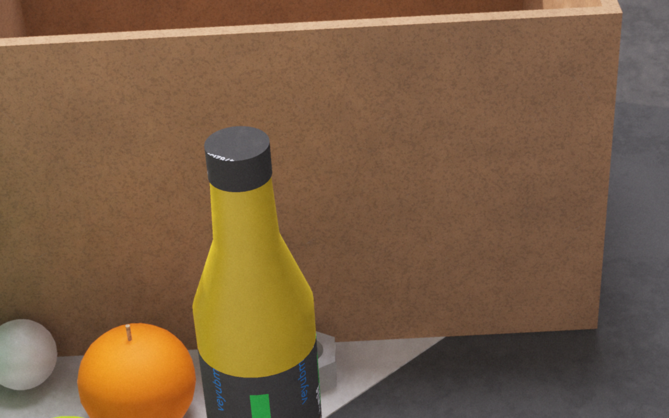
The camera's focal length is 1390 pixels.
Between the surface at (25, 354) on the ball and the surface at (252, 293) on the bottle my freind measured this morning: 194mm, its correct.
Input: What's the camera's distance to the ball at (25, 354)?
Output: It's 711mm away.
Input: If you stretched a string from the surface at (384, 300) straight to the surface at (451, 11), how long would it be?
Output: Straight line: 261mm.
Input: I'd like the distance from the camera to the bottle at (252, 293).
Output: The camera is 567mm from the bottle at (252, 293).
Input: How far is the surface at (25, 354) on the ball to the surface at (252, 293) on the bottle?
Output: I'll go with the given 194mm.
